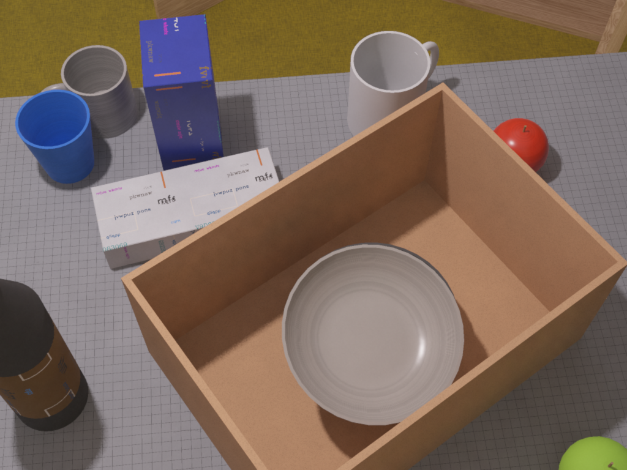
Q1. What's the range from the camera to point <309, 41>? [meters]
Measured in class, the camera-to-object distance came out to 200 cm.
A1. 2 meters.

